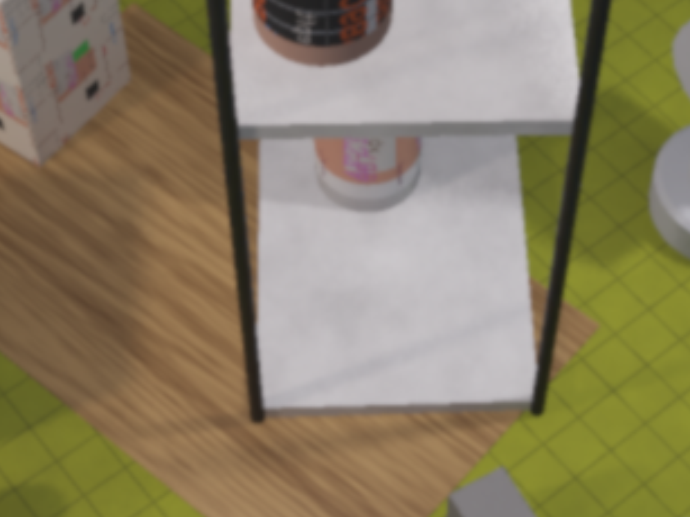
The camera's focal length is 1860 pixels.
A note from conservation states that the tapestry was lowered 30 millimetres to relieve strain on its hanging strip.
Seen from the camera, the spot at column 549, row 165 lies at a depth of 1205 millimetres.
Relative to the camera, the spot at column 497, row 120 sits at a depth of 867 millimetres.
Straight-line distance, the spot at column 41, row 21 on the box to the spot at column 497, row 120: 363 millimetres.
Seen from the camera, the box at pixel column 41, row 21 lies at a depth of 1117 millimetres.
